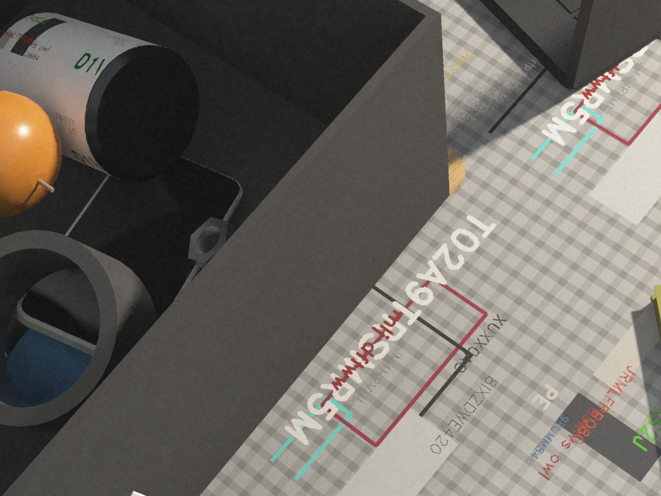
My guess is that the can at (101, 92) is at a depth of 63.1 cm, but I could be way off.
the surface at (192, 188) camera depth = 83.3 cm.
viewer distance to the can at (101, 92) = 76.2 cm.
